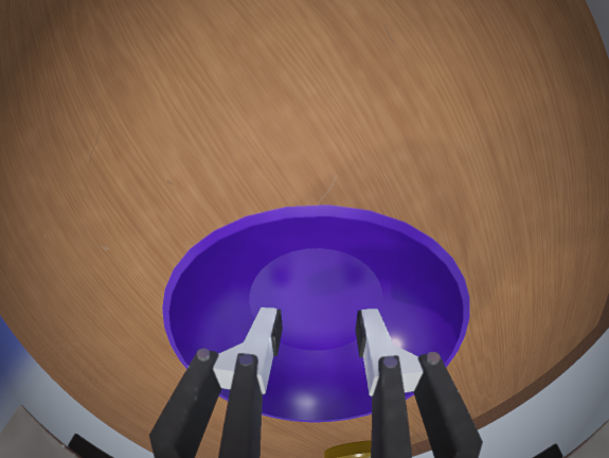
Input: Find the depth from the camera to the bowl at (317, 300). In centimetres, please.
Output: 11.7
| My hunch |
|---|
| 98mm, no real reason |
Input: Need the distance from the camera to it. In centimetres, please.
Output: 11.7
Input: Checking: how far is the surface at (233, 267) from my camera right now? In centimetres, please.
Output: 10
